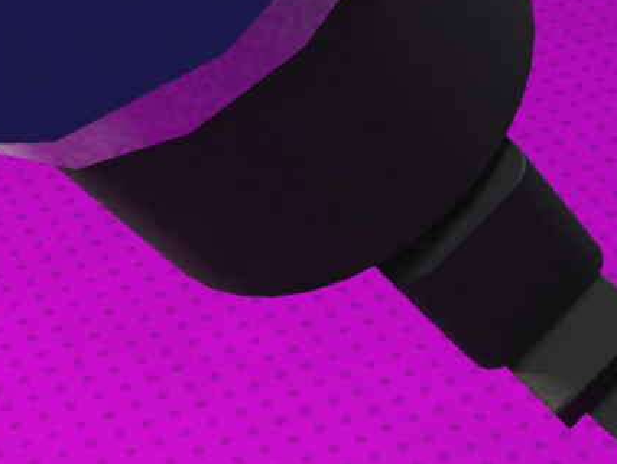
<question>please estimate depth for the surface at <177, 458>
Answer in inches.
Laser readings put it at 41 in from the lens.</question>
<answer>41</answer>
